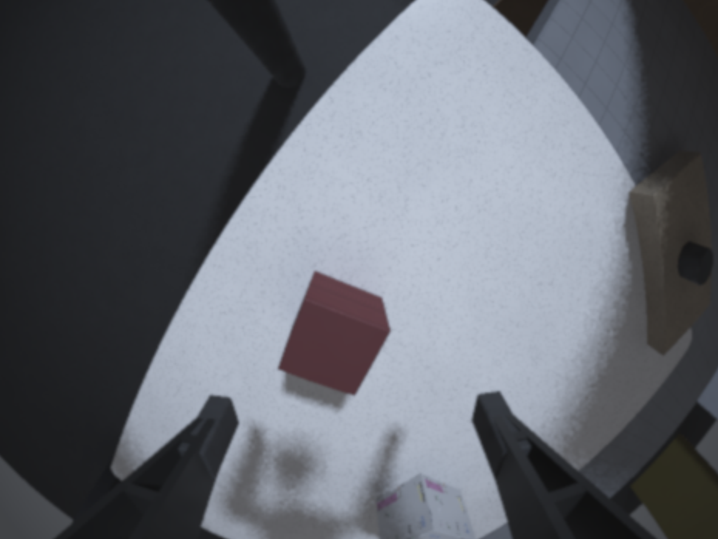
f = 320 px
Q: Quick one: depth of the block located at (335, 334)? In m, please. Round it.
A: 0.14 m.
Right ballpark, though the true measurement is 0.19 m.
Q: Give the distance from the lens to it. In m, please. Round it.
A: 0.19 m.
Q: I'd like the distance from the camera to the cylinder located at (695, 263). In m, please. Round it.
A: 0.18 m.
